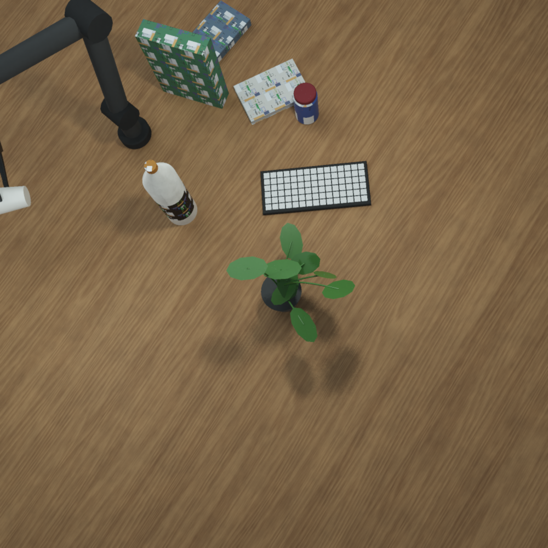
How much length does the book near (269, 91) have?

approx. 19 centimeters

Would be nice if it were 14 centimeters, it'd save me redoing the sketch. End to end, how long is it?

approx. 19 centimeters

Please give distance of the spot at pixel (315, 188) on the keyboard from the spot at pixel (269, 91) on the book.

approx. 34 centimeters

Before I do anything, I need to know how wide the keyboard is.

approx. 13 centimeters

